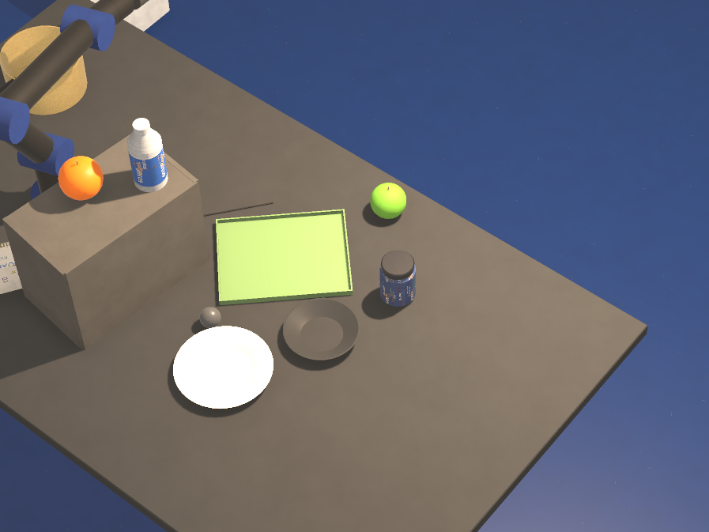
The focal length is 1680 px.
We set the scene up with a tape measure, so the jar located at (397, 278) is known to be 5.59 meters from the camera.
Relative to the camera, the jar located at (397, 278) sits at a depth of 5.59 meters.
